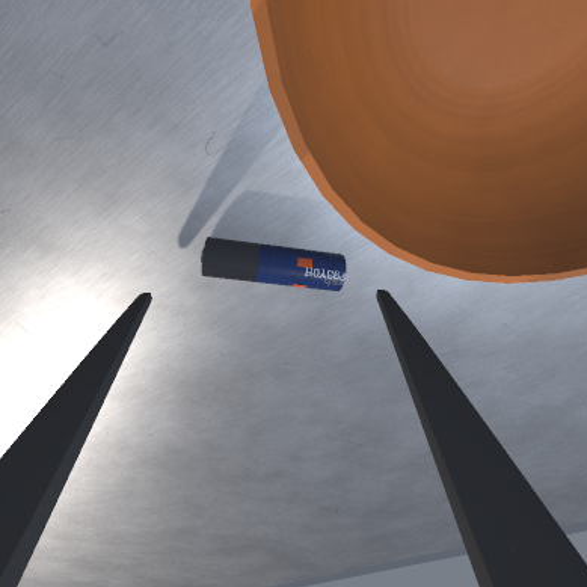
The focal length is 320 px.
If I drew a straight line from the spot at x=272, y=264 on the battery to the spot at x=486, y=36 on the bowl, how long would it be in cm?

11.2 cm

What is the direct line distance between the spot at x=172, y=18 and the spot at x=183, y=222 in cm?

7.7 cm

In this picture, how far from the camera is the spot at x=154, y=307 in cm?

17.7 cm

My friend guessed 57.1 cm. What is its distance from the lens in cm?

17.7 cm

